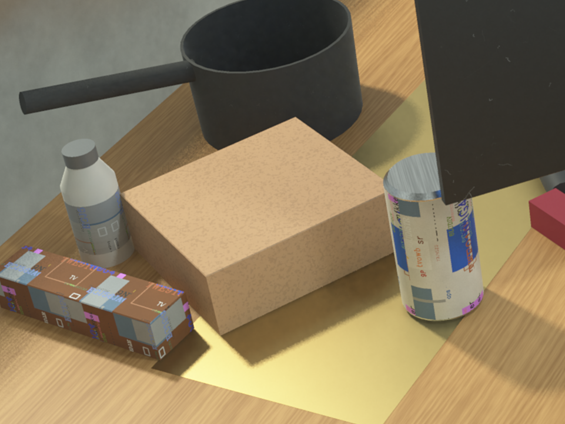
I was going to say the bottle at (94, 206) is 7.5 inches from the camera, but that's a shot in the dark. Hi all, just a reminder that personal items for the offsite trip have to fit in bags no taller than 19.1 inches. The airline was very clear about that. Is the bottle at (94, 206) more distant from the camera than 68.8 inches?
no
